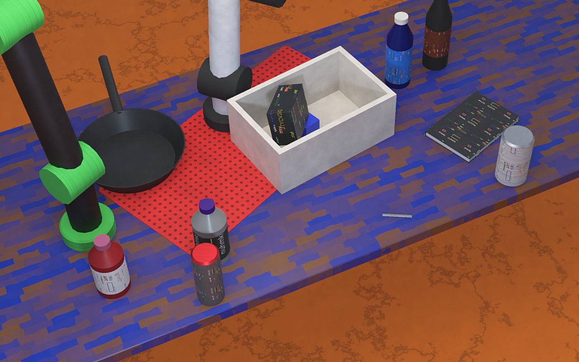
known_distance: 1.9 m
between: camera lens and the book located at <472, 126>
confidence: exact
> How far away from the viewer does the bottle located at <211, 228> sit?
1.63 m from the camera.
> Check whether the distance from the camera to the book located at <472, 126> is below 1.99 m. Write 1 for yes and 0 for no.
1
